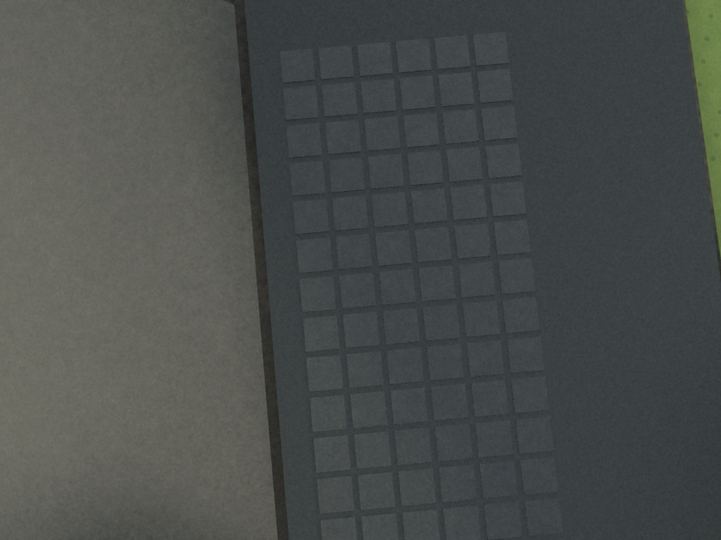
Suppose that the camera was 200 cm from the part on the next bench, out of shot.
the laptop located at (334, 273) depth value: 77 cm
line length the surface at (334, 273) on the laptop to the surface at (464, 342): 7 cm
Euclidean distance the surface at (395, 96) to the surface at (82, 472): 26 cm
